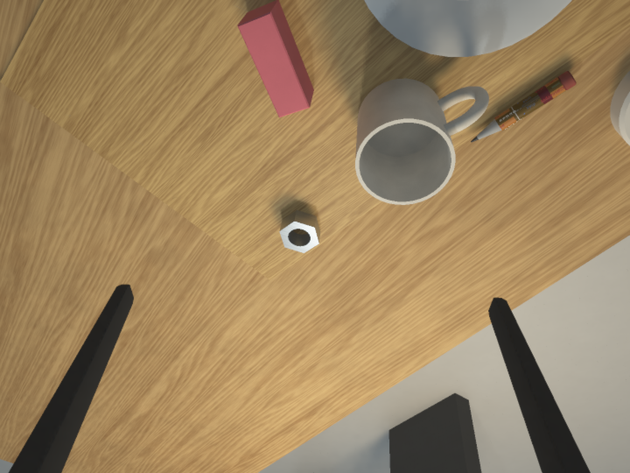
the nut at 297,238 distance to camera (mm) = 514
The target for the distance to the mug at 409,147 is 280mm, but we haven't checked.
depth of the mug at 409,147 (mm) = 436
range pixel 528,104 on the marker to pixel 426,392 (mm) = 1708
